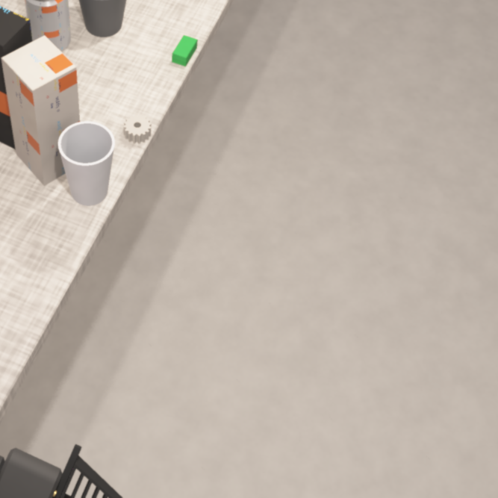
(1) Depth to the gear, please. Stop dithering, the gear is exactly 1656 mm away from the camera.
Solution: 1656 mm
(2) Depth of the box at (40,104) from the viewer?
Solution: 1450 mm
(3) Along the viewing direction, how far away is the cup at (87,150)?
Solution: 1569 mm
